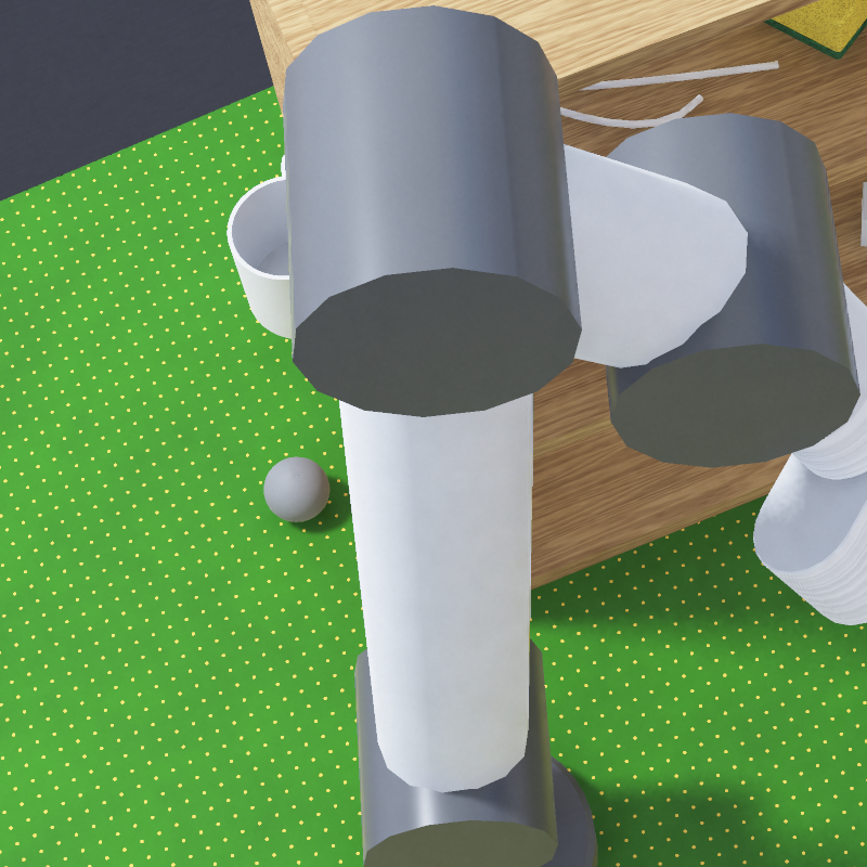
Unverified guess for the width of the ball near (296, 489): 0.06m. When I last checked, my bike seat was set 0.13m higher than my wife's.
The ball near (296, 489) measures 0.04m across.
